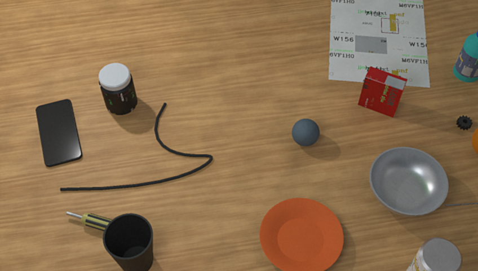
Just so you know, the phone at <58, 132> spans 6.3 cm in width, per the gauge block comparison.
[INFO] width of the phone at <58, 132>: 6.3 cm
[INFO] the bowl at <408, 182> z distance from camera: 100.1 cm
